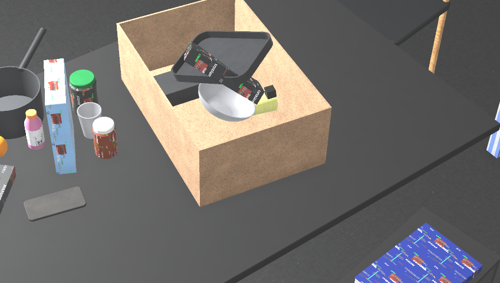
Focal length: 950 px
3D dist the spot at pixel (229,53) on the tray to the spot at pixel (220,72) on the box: 0.14 meters
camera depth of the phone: 2.62 meters
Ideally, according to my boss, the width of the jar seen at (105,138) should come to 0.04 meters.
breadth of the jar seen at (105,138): 0.06 meters
